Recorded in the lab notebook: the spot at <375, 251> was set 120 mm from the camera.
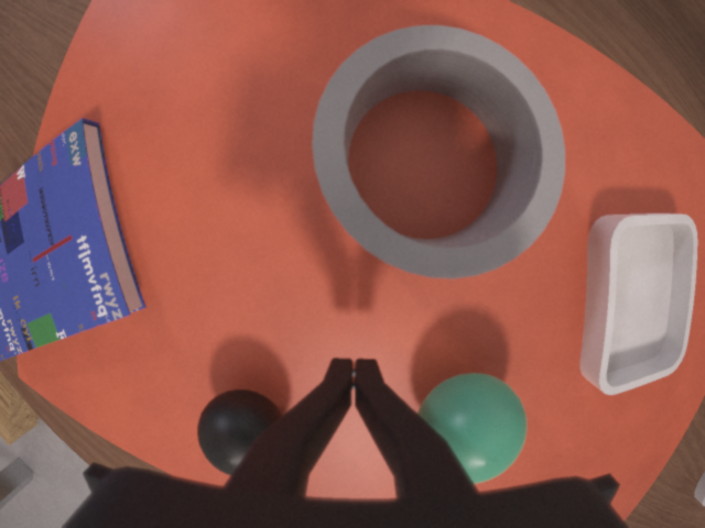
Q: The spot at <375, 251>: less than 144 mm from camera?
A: Yes
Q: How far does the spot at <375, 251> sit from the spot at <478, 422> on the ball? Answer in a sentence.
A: The segment joining the spot at <478, 422> on the ball and the spot at <375, 251> has a length of 83 mm.
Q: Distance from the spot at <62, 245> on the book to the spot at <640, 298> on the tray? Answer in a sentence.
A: From the spot at <640, 298> on the tray to the spot at <62, 245> on the book it is 348 mm.
